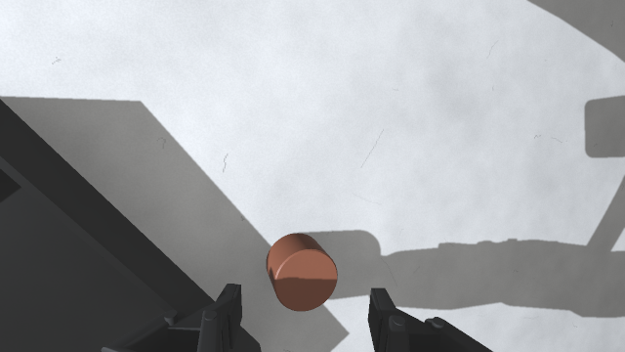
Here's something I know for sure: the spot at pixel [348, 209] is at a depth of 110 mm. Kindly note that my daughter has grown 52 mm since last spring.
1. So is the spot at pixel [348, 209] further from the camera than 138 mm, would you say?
no
